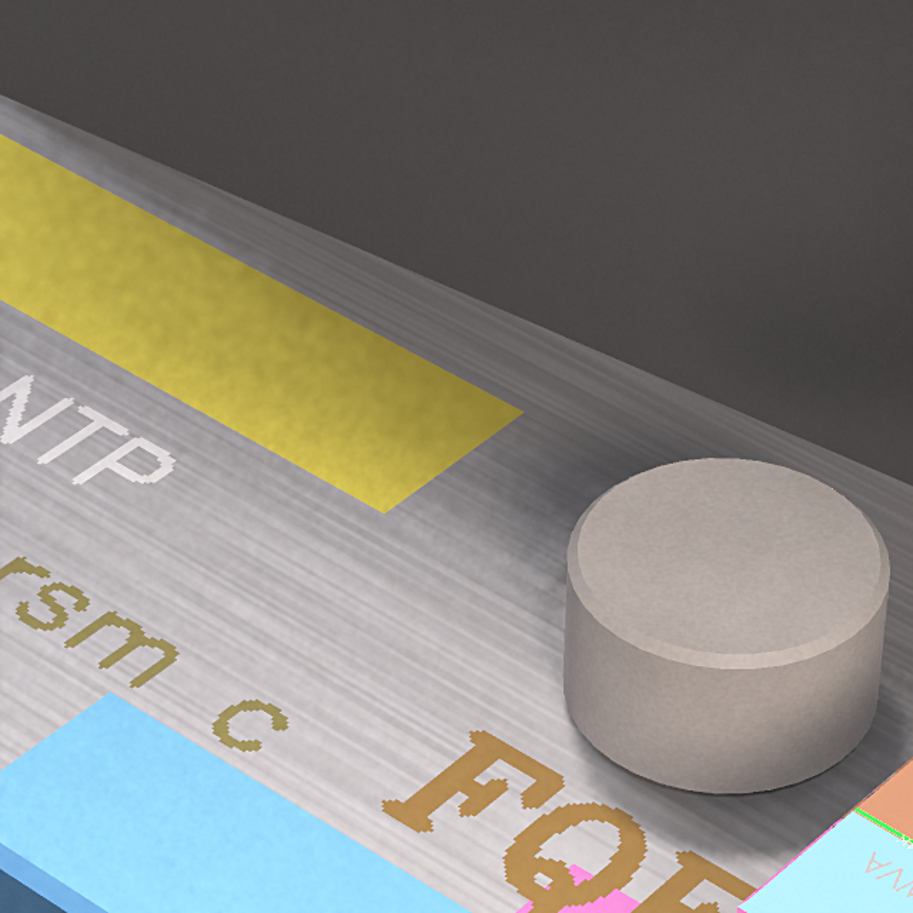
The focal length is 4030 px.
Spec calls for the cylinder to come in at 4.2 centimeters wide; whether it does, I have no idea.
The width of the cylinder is 4.1 centimeters.
